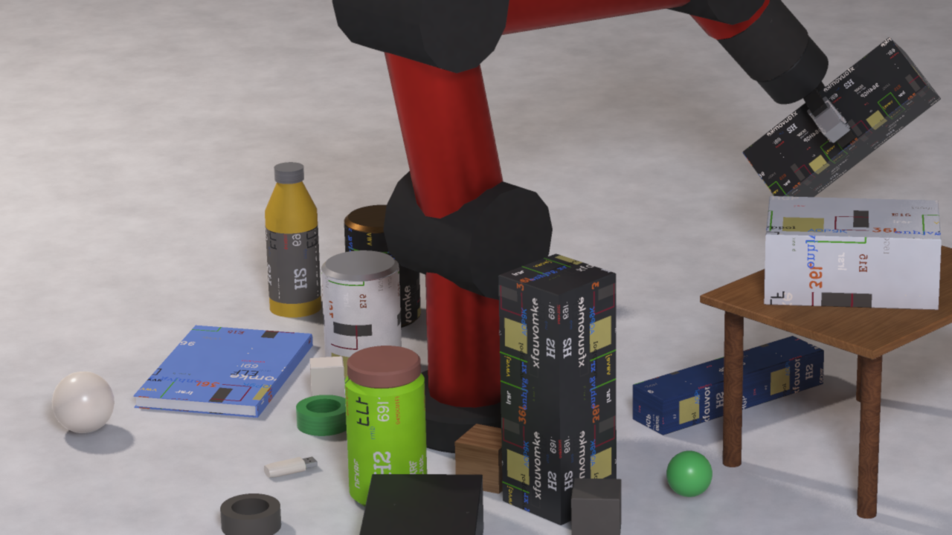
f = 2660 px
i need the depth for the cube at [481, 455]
7.6ft or so.
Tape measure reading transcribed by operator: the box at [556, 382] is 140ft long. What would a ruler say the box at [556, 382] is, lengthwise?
140ft can't be right. It looks like about 0.7ft.
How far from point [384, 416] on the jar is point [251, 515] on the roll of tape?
Roughly 0.5ft.
